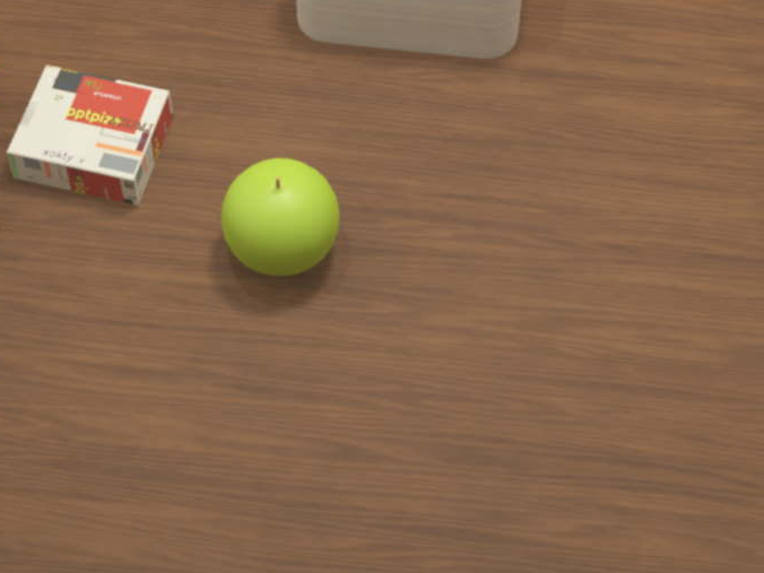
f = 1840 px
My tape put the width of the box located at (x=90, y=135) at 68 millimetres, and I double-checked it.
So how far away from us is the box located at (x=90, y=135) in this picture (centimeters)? The camera is 88.2 cm from the box located at (x=90, y=135).
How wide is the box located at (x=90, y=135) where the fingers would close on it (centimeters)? 6.8 cm wide.
